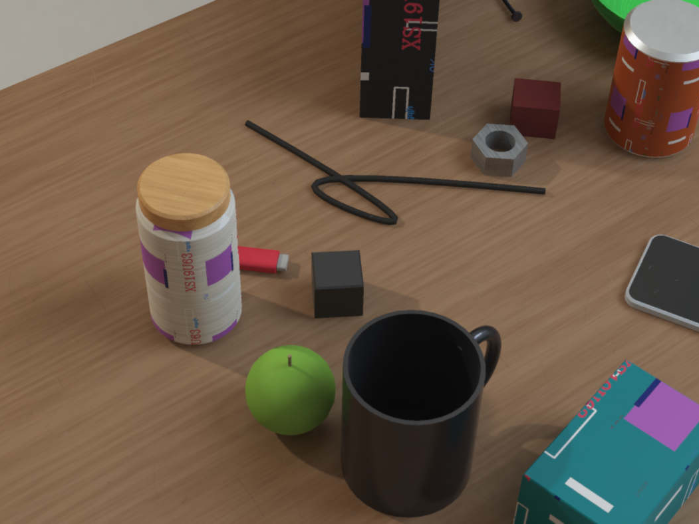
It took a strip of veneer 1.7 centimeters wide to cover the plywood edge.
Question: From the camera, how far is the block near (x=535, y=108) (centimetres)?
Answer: 114.4 centimetres.

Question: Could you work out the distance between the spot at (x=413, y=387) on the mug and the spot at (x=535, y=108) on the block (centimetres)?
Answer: 29.2 centimetres.

